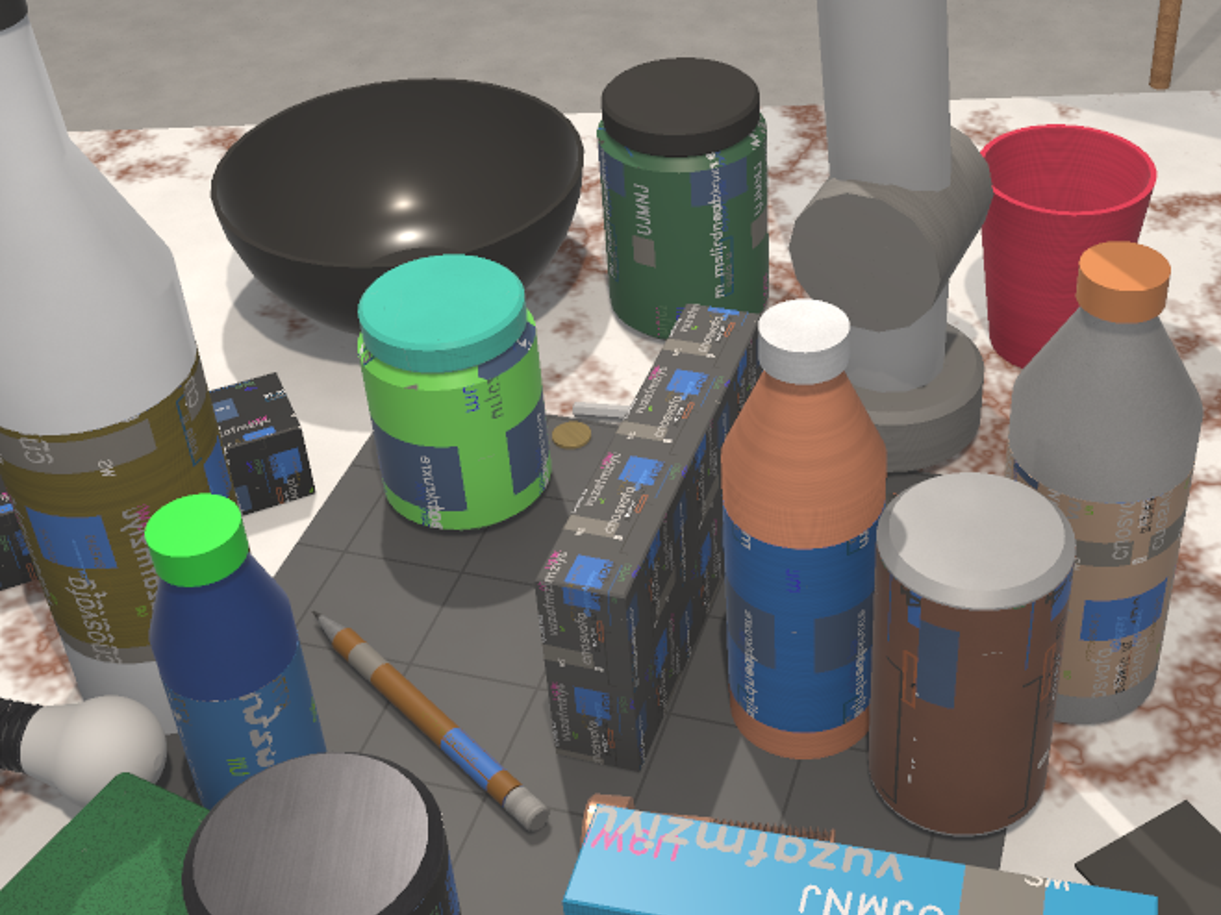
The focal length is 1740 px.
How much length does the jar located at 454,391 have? 4.6 in.
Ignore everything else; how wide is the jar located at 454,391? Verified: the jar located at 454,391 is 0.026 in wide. It looks closer to 2.9 in, so I'd double-check that 0.026 in.
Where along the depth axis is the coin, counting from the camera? 31.8 in.
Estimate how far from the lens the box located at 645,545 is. 24.3 in.
